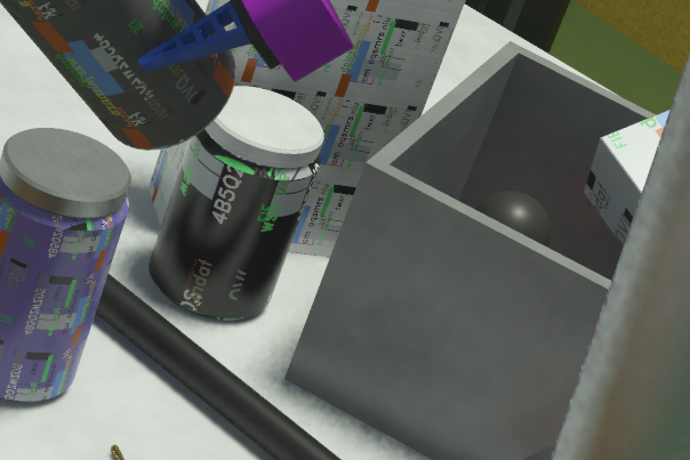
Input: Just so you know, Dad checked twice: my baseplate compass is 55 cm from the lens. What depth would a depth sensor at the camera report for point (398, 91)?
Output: 153.8 cm
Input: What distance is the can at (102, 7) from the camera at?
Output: 92.8 cm
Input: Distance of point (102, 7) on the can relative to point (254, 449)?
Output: 51.5 cm
